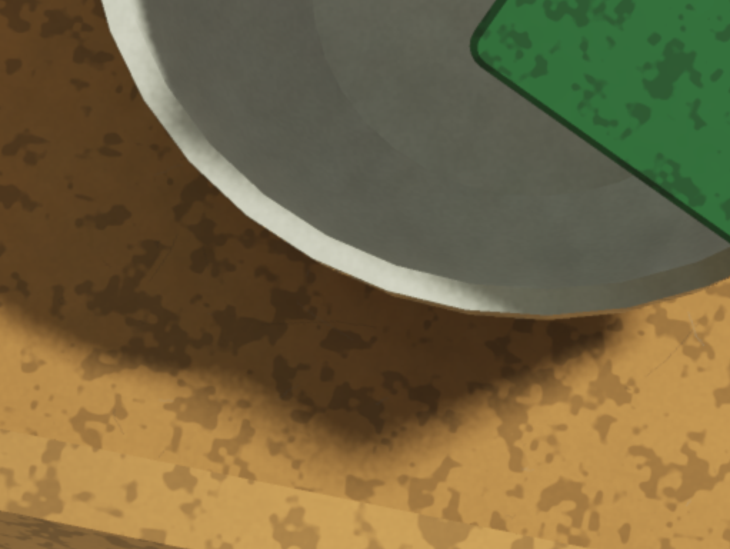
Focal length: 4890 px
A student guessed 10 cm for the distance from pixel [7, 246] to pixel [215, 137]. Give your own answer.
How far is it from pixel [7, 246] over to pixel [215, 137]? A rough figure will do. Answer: 4 cm
